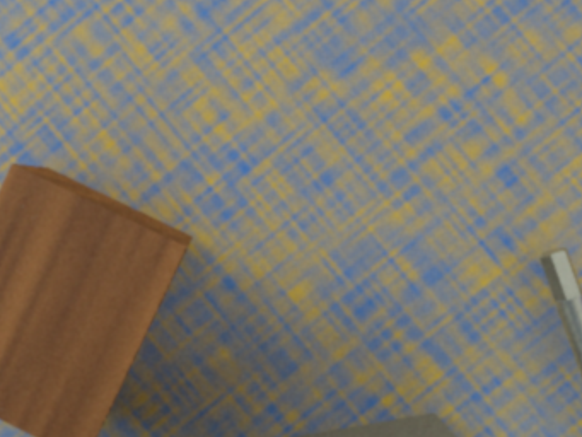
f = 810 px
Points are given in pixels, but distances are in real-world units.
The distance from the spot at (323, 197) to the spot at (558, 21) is 2.6 in.
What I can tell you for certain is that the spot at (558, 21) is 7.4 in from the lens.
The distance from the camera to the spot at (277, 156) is 7.2 in.
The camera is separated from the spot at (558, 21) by 7.4 in.
